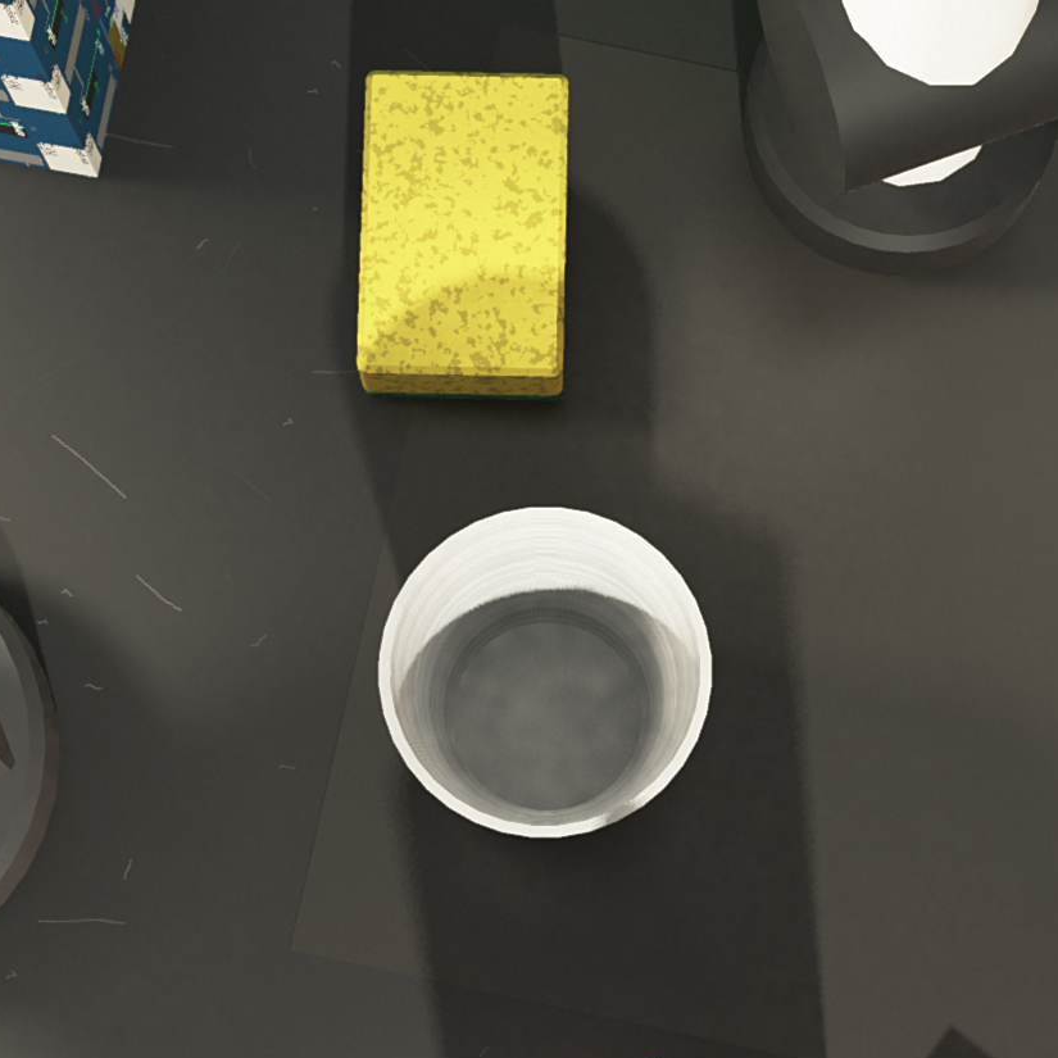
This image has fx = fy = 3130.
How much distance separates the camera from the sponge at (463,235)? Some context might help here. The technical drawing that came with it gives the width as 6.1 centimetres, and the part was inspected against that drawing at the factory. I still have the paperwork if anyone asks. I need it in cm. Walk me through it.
Physical size ≈ 6.1 cm (your figure)
Opposite edges: (362, 233), (565, 237)
Size in pixels = √((565 − 362)² + (237 − 233)²) = 203 px
Depth = focal length × physical size ÷ size in pixels = 3130 × 6.1 ÷ 203 = 94.1 cm
